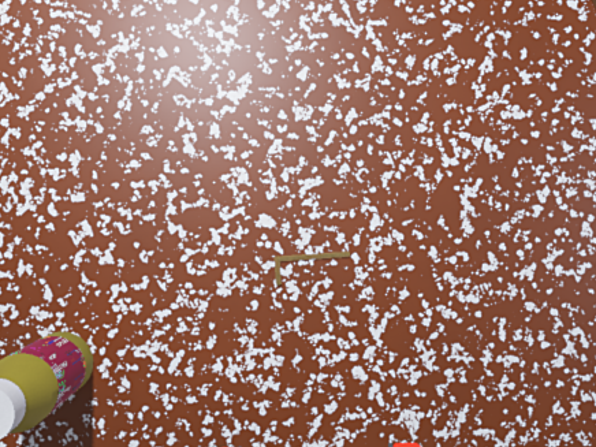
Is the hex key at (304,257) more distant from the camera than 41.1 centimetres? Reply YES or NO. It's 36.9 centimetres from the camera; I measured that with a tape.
NO
